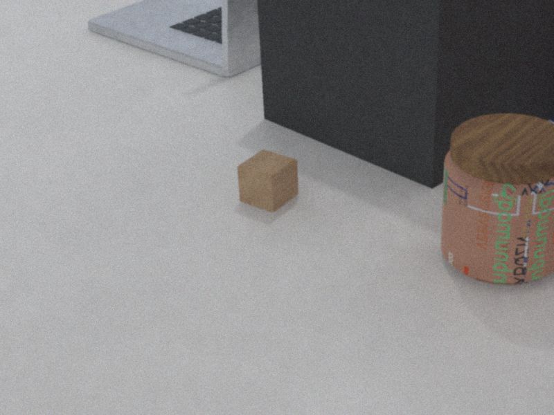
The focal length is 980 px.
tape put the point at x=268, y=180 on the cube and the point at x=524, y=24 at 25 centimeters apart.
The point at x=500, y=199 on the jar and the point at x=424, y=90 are 15.1 centimeters apart.
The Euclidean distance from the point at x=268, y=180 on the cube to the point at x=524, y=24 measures 25 centimeters.
